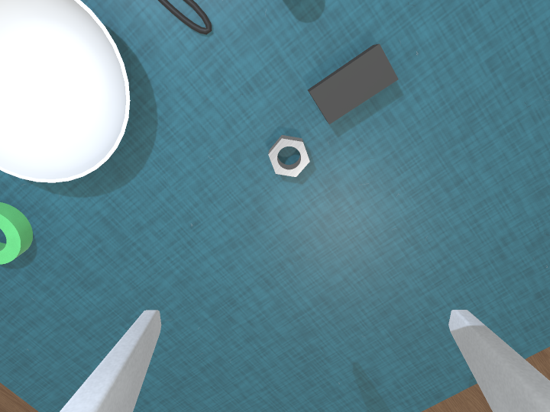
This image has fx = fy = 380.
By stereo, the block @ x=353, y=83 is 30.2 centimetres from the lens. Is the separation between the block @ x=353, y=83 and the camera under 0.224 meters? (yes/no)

no

